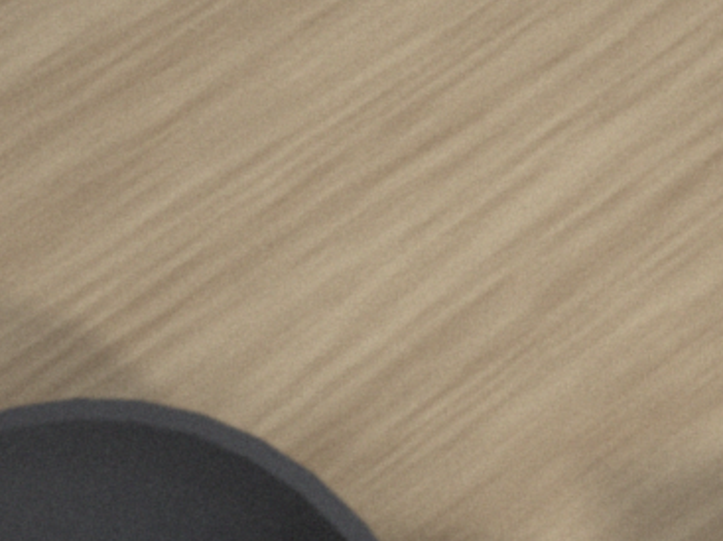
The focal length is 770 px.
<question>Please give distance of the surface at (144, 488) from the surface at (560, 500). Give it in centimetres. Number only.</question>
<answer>6.3</answer>
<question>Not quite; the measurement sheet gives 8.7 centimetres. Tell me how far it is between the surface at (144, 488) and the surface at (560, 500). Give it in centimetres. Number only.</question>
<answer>8.7</answer>
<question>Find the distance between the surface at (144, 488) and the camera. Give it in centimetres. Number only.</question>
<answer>15.6</answer>
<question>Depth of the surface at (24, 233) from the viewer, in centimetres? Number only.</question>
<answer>20.9</answer>
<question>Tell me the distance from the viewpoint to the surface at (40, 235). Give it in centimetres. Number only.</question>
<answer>20.7</answer>
